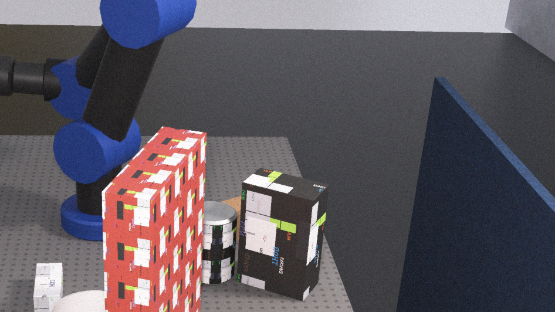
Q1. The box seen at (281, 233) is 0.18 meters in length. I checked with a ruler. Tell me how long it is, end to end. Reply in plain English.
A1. 0.18 meters, as you mentioned.

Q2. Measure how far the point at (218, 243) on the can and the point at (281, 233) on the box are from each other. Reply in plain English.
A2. It comes to 0.1 meters.

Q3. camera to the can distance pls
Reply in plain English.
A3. Depth: 1.34 meters.

